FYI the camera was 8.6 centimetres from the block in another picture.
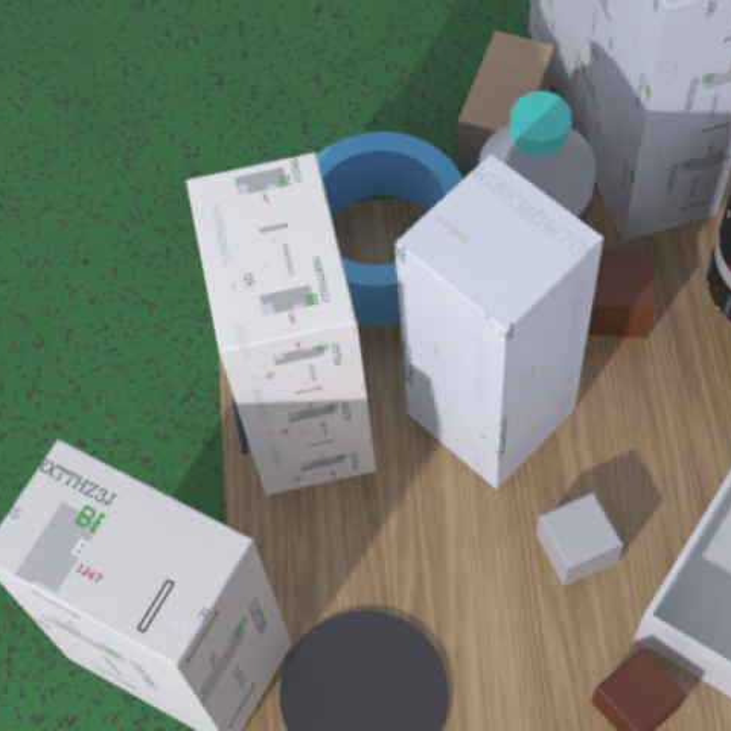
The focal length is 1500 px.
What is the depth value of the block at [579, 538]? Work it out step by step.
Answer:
Actual span ≈ 3.6 cm
Edges: (548, 552), (611, 523)
Span in the image = √((611 − 548)² + (552 − 523)²) = 69 px
Depth = focal length × actual span ÷ span in the image = 1500 × 3.6 ÷ 69 = 78.3 cm
